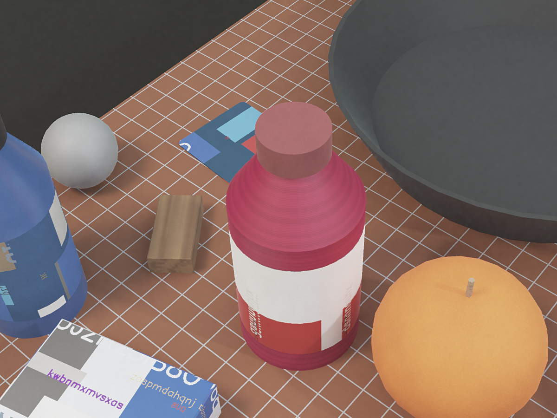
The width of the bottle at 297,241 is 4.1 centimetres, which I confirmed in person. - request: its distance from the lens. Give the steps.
Real size = 4.1 cm (from the question)
Opposite edges: (229, 232), (364, 239)
Size in pixels = √((364 − 229)² + (239 − 232)²) = 135 px
Focal length ≈ 840 px
Depth = focal length × real size ÷ size in pixels = 840 × 4.1 ÷ 135 = 25.5 cm
